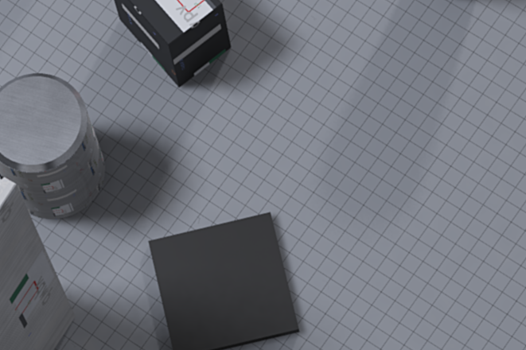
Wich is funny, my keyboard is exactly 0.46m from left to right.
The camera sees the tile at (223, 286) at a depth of 1.98m.
